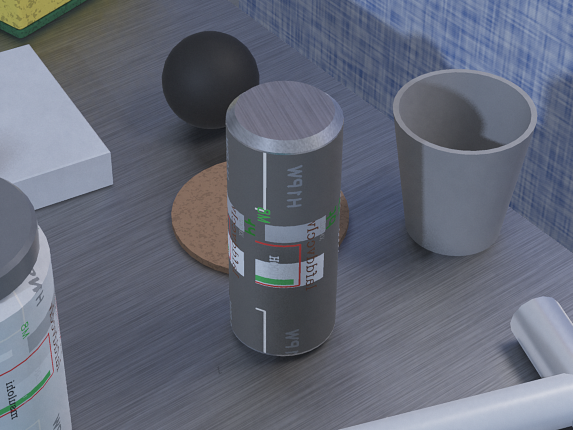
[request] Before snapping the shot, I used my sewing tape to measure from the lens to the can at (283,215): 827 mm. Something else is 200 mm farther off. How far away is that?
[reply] 1027 mm
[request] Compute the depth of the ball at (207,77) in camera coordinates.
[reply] 1029 mm
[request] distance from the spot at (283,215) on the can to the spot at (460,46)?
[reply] 566 mm
